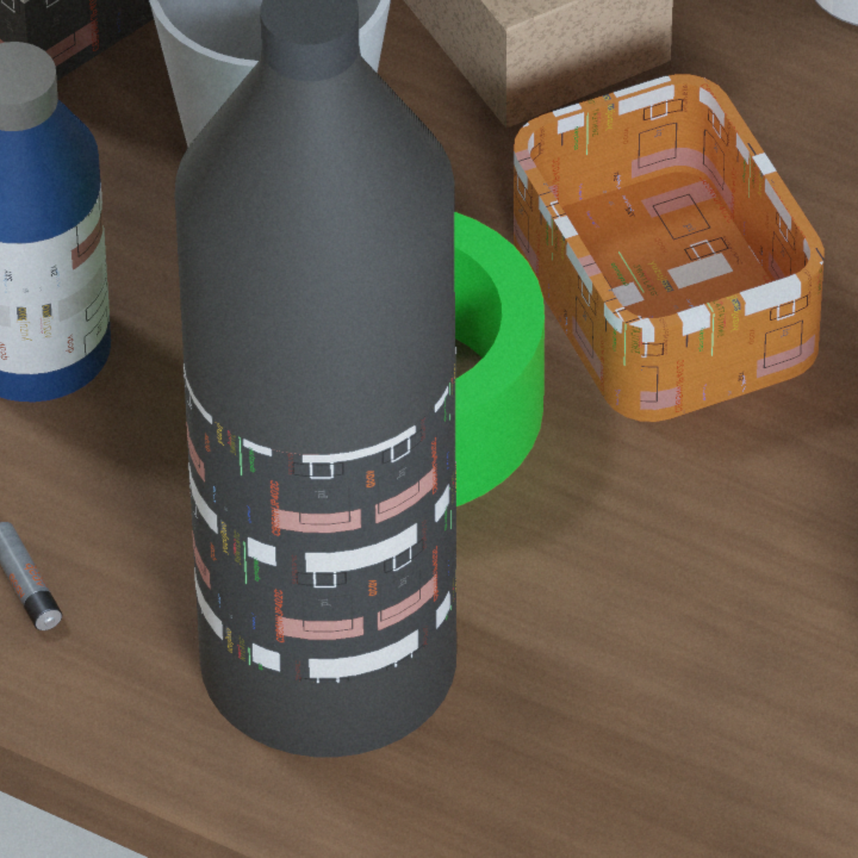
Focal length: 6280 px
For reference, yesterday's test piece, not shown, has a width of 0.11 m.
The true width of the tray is 0.09 m.
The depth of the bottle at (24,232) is 2.16 m.
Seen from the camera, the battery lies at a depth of 2.16 m.
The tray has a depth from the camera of 2.27 m.
